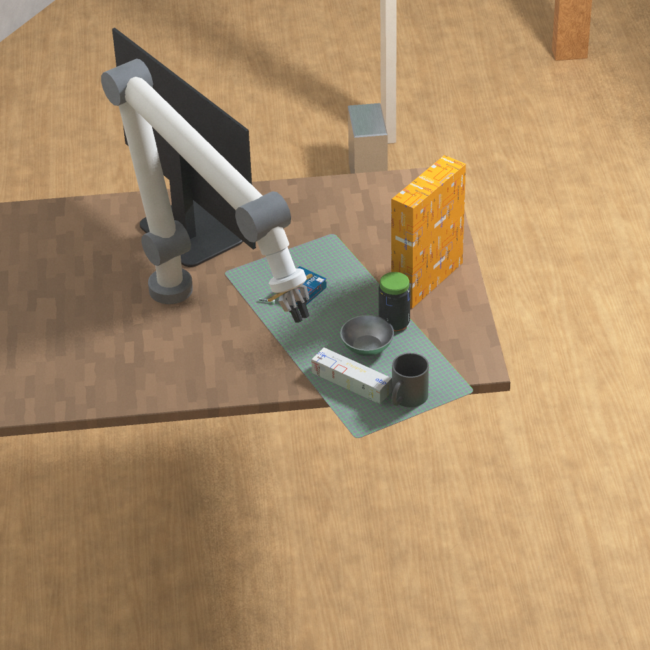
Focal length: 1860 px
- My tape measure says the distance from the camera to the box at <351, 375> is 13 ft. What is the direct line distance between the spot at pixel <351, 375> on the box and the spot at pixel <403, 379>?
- 0.4 ft
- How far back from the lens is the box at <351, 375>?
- 13 ft
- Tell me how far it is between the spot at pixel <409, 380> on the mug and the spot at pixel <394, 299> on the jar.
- 0.8 ft
